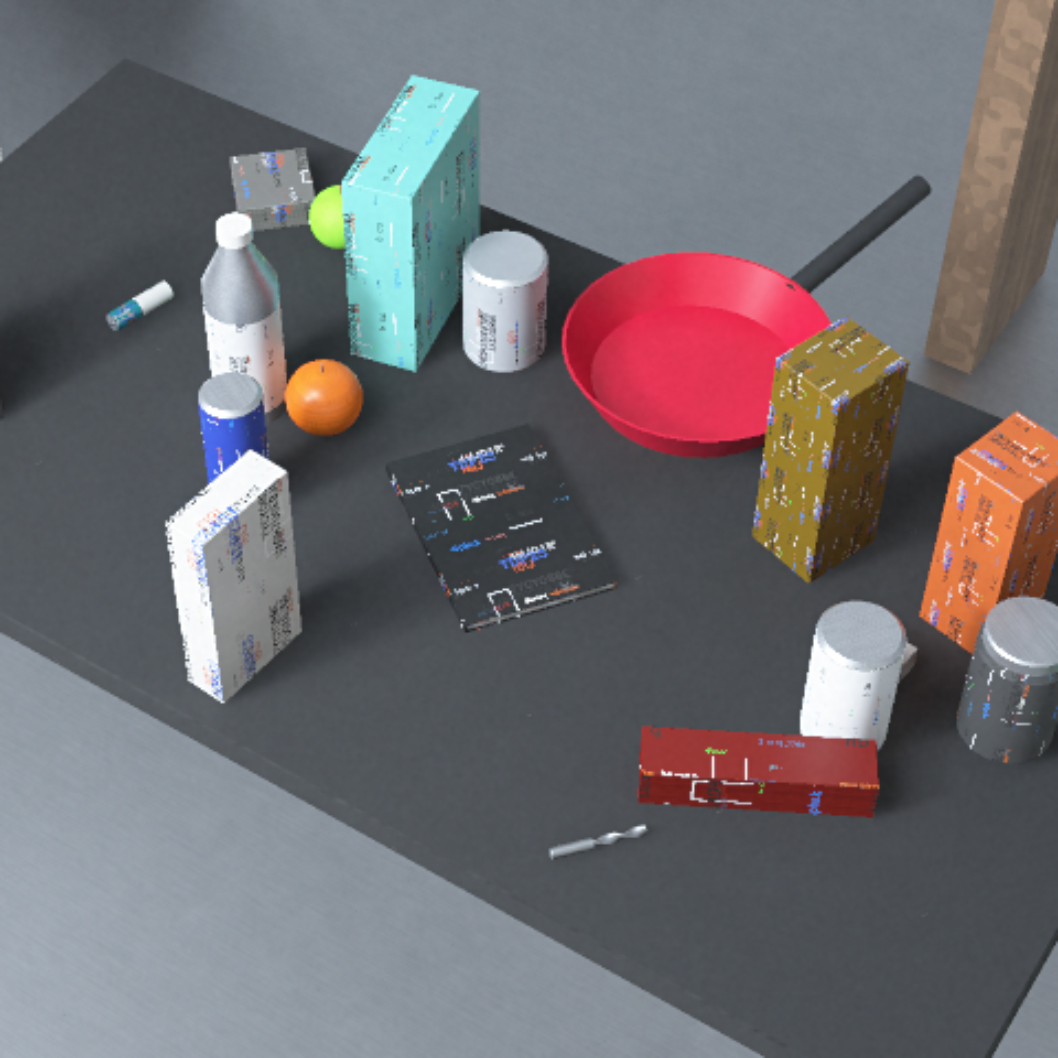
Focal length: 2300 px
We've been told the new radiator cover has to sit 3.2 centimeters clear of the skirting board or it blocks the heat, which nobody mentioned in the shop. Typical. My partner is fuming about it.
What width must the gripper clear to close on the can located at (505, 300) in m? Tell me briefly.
In reality, the can located at (505, 300) is 0.07 metres wide.
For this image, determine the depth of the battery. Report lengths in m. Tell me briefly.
Relative to the camera, the battery sits at a depth of 2.12 metres.
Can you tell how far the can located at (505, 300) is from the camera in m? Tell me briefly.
The camera is separated from the can located at (505, 300) by 1.99 metres.
